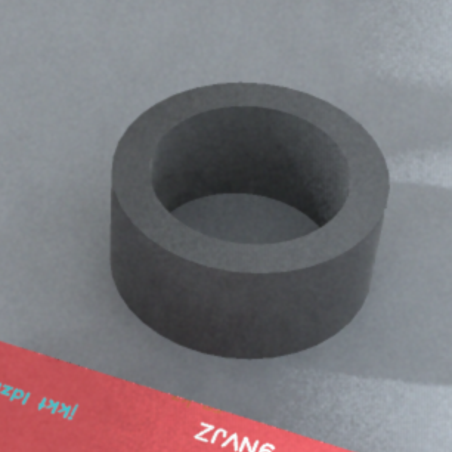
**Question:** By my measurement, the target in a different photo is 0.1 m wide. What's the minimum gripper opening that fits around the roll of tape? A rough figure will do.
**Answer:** 0.1 m

